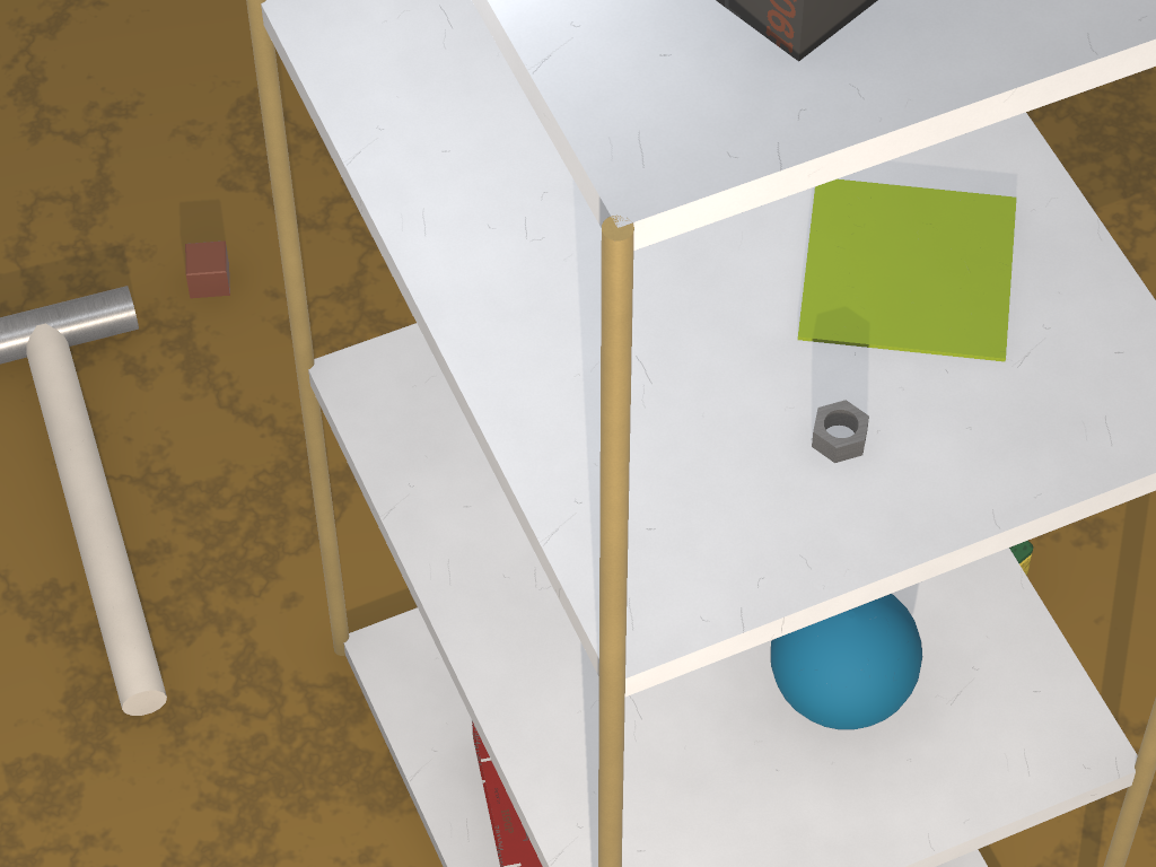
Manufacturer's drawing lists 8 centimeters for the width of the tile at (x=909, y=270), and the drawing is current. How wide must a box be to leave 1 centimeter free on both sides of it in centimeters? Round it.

10 centimeters.

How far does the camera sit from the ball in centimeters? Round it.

134 centimeters.

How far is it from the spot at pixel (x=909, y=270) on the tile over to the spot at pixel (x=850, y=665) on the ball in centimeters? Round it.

21 centimeters.

